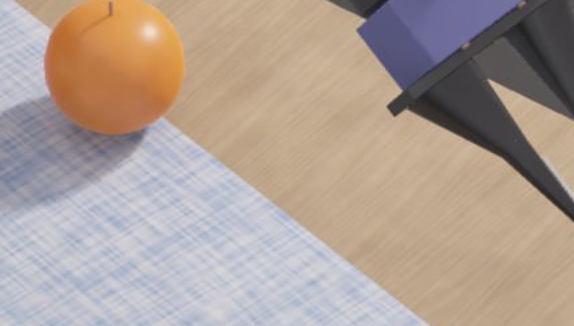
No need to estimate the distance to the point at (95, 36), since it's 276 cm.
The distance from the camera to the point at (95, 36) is 276 cm.
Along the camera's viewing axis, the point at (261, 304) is 268 cm out.
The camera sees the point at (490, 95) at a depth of 208 cm.
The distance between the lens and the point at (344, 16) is 292 cm.
